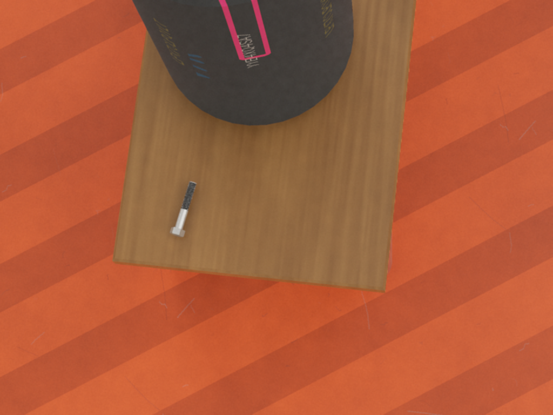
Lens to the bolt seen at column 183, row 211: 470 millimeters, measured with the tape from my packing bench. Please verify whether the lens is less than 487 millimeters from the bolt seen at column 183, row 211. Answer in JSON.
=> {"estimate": true}
